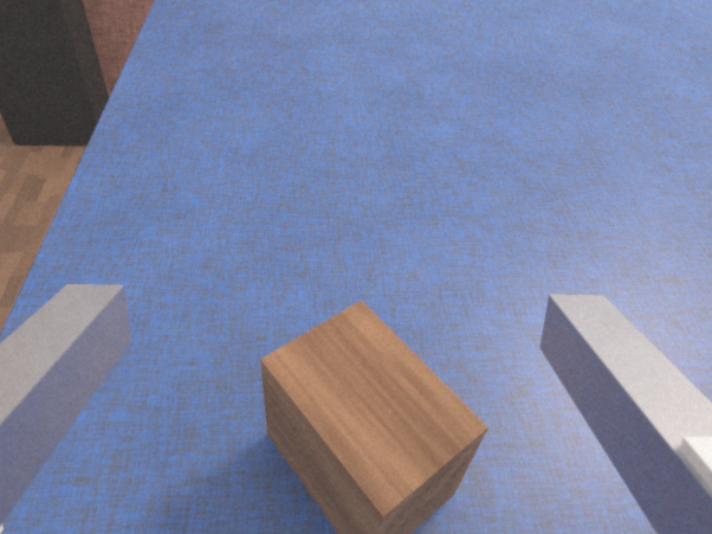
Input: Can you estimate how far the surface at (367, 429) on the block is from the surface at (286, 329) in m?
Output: ~0.119 metres
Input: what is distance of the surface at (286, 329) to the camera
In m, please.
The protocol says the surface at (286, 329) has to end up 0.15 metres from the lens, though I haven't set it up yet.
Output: Somewhere near 0.313 metres.
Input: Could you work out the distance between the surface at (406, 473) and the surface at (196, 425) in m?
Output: About 0.121 metres, straight-line.
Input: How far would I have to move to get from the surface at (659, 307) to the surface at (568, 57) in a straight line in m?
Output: ~0.339 metres
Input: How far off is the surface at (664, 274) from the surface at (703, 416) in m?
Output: Straight line: 0.306 metres.
